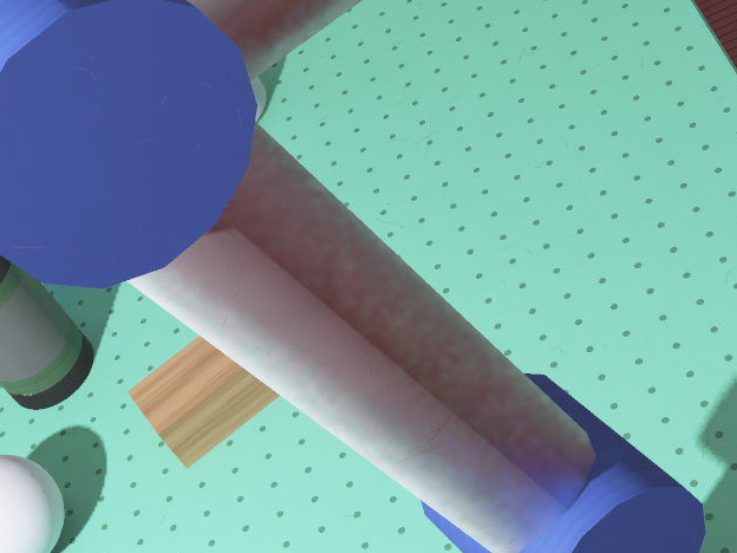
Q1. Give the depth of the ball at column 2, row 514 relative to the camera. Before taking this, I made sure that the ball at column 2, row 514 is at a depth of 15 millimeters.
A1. It looks closer to 850 millimeters, so I'd double-check that 15 millimeters.

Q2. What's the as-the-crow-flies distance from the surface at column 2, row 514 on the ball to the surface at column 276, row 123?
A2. It's about 343 millimeters.

